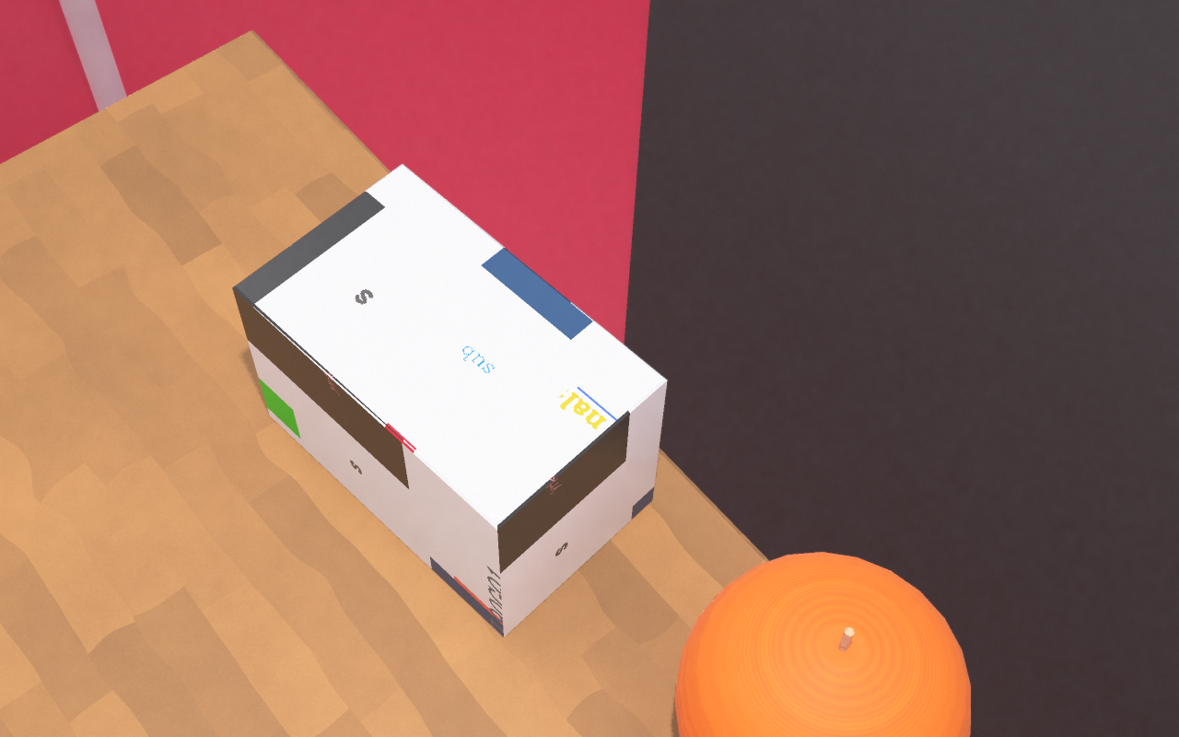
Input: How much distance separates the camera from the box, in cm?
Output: 45 cm from the camera.
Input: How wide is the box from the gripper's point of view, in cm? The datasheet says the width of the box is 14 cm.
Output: Based on your figure, 14 cm.
